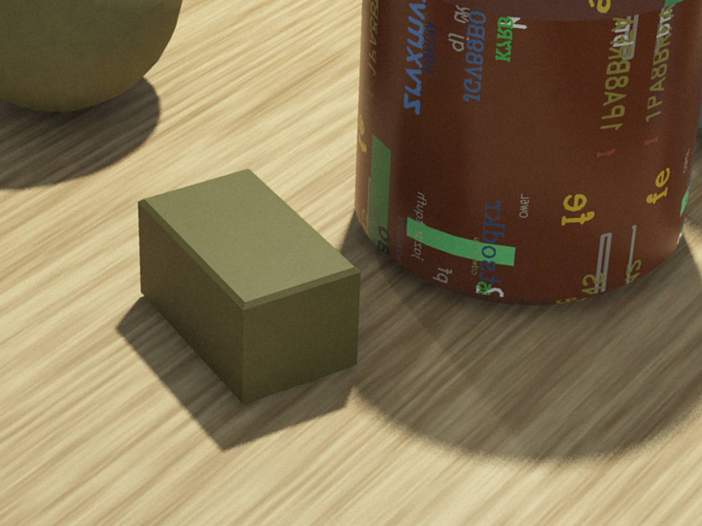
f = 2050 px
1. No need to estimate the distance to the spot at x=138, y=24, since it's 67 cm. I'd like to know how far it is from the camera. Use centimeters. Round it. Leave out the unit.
67
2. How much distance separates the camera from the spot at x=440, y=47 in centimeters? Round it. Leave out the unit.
57
